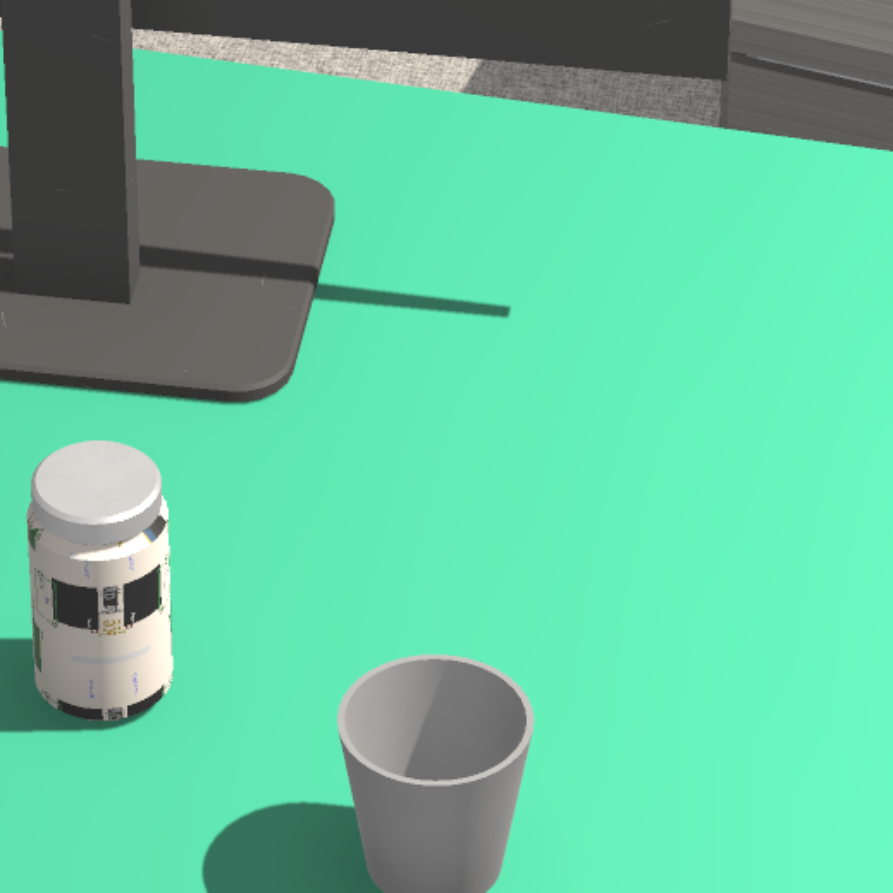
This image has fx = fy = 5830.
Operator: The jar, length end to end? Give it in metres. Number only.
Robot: 0.12
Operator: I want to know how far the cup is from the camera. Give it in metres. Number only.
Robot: 2.46
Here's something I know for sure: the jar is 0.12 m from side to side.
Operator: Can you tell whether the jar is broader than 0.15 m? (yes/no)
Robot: No.
